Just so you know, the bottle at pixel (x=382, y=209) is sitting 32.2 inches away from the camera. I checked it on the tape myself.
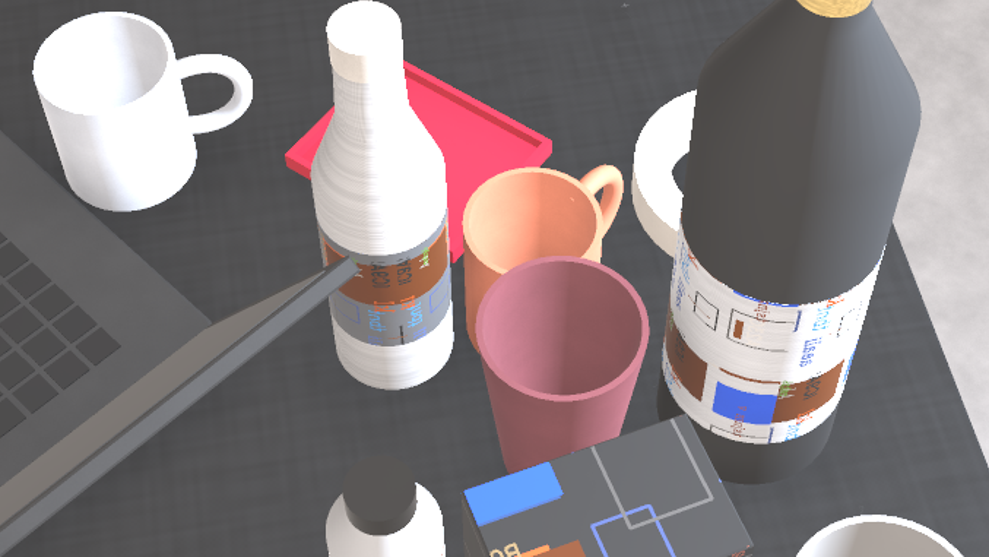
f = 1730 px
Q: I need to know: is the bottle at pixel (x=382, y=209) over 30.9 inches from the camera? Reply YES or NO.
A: YES
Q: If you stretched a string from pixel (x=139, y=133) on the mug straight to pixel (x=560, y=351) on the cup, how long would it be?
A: 10.6 inches
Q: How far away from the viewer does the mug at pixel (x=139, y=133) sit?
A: 38 inches
